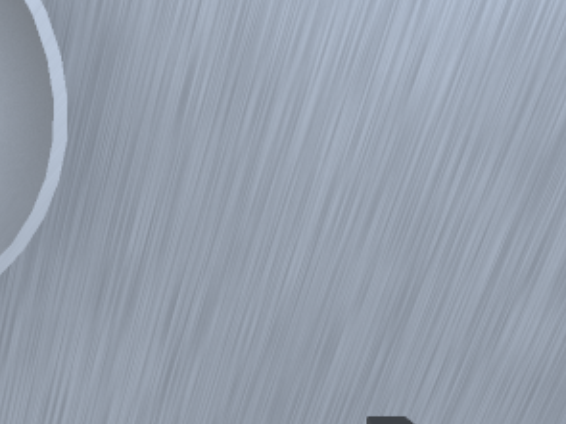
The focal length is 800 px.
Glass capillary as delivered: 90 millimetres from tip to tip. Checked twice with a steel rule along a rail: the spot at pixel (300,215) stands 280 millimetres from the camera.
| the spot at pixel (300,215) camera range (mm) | 280 |
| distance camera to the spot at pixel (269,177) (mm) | 275 |
